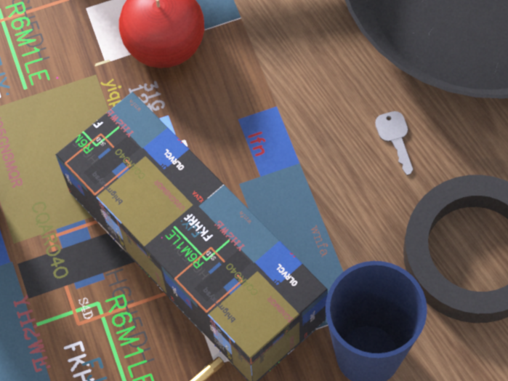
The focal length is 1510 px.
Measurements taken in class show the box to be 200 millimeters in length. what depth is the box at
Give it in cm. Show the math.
Actual size ≈ 20.0 cm (given)
Edges: (90, 126), (297, 345)
Size in the image = √((297 - 90)² + (345 - 126)²) = 301 px
Depth = focal length × actual size / size in the image = 1510 × 20.0 / 301 = 100.3 cm
